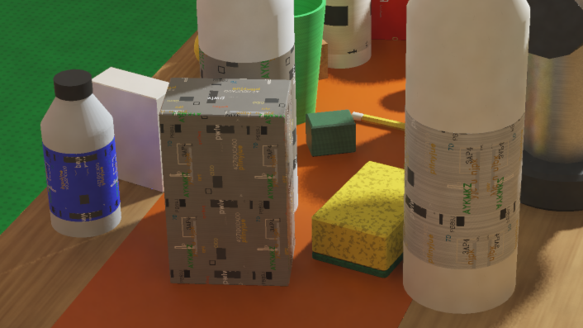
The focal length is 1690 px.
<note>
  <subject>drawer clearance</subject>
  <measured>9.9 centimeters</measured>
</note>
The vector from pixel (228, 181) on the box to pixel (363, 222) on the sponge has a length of 11.8 centimeters.
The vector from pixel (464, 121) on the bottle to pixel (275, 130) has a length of 14.4 centimeters.
